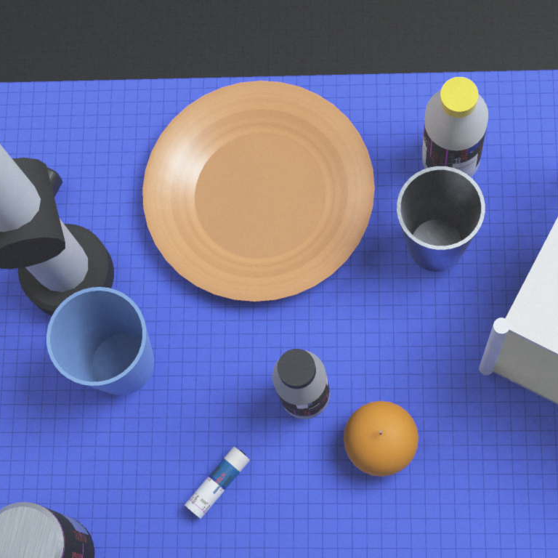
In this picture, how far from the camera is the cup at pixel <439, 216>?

Roughly 118.3 cm.

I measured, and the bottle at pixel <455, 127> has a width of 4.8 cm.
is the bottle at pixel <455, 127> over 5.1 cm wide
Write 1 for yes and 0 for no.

0

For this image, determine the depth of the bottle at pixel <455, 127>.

Roughly 101.6 cm.

